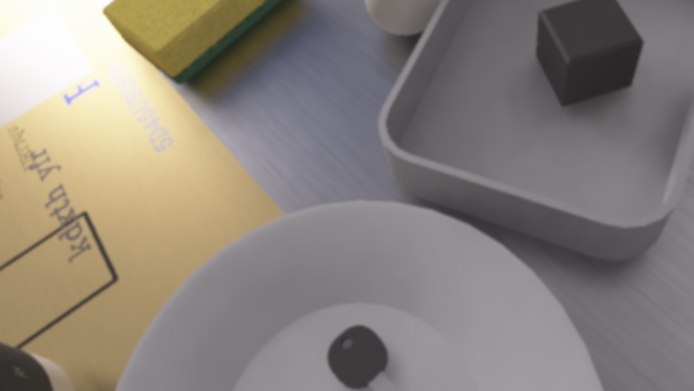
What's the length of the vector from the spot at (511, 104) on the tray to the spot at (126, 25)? roughly 19.8 cm
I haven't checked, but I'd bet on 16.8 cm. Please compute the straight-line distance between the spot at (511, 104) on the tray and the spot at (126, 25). roughly 19.8 cm
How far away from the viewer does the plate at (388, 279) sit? roughly 23.1 cm
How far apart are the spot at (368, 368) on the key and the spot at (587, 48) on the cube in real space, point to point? roughly 14.8 cm
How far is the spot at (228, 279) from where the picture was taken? roughly 23.9 cm
